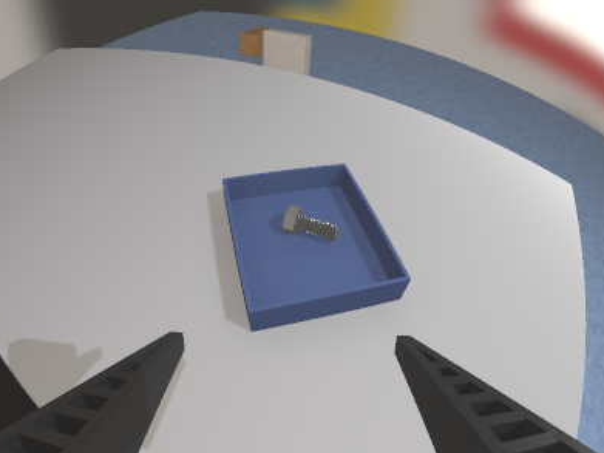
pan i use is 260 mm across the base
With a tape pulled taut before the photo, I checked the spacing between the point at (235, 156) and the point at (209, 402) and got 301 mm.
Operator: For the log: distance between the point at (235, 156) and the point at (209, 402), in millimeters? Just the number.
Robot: 301
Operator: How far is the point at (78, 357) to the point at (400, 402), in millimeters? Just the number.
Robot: 267
